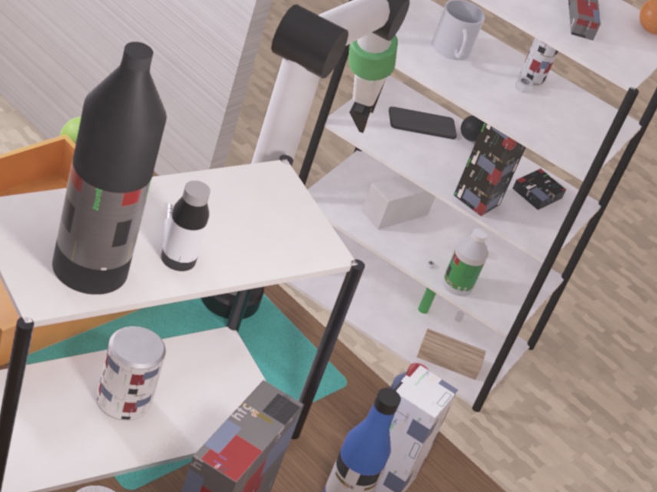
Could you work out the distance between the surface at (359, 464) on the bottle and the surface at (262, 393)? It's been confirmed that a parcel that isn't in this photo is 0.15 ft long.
0.5 ft
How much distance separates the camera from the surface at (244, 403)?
6 ft
